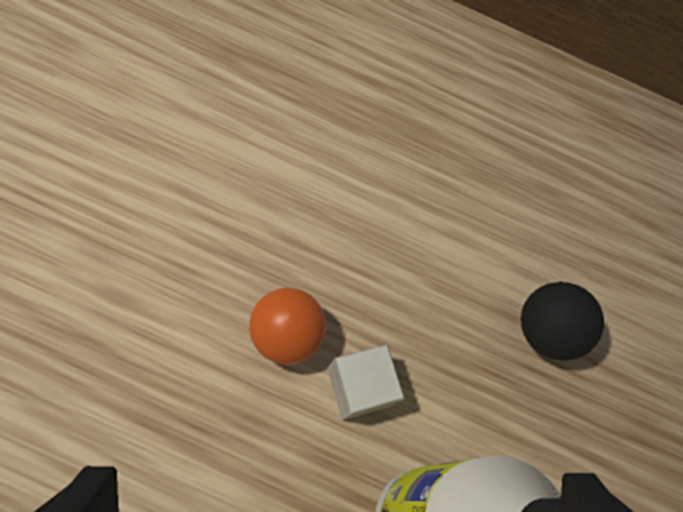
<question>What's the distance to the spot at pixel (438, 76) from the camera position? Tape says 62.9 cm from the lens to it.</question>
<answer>62.9 cm</answer>
